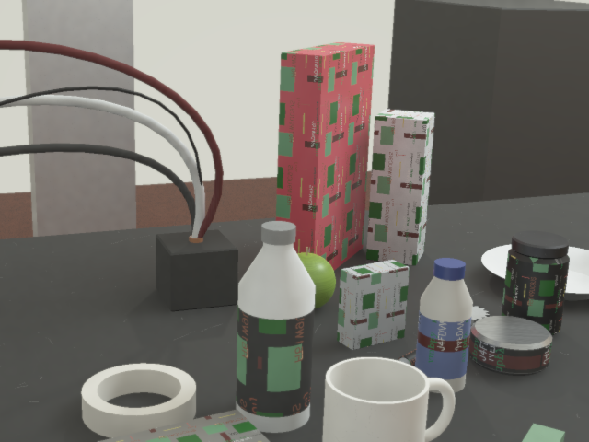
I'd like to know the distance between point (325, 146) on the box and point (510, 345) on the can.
35.1 cm
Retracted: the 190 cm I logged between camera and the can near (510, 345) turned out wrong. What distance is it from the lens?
91.5 cm
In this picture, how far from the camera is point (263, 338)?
77.3 cm
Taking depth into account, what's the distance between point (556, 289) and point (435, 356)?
20.9 cm
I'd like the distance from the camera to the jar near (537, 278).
99.4 cm
